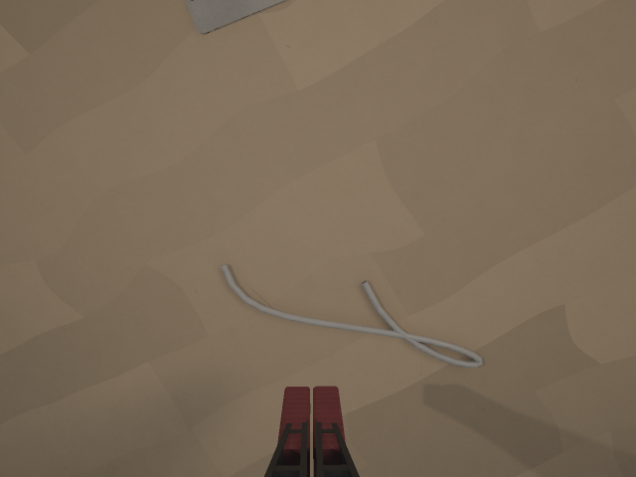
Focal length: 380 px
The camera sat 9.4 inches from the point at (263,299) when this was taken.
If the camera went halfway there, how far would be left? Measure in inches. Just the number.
4.7

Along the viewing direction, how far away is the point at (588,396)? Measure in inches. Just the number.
9.8

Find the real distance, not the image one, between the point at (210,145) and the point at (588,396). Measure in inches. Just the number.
11.4

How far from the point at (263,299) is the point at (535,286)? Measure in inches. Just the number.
6.7

